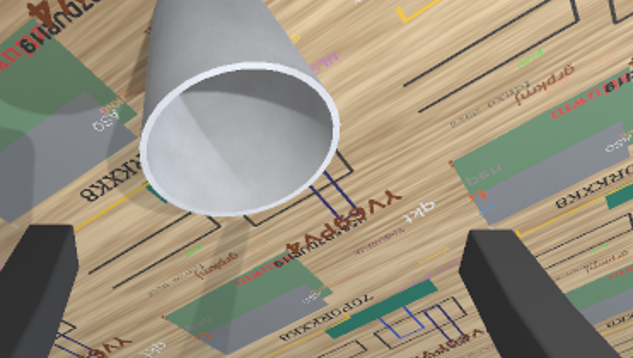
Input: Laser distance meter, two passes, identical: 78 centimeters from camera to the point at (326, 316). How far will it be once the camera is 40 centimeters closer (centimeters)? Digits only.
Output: 38
